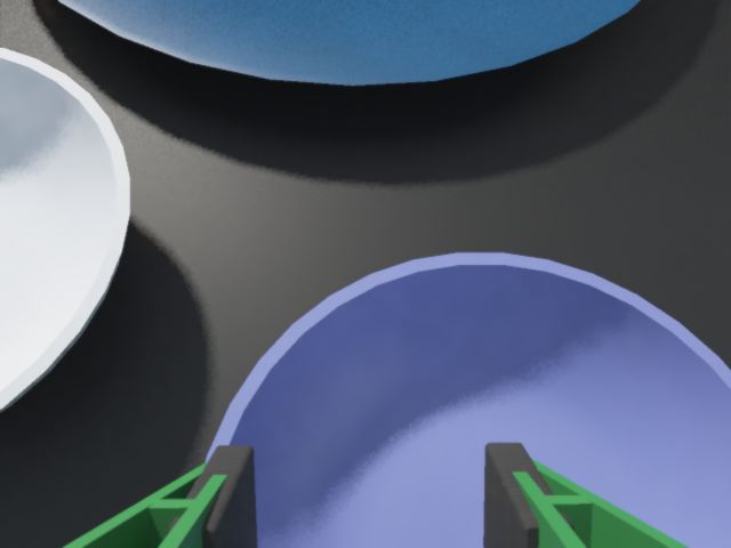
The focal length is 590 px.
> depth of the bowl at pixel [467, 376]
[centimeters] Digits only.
14
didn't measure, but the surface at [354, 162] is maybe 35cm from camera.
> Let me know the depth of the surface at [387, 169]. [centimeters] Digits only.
17.2
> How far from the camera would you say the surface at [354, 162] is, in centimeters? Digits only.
17.3
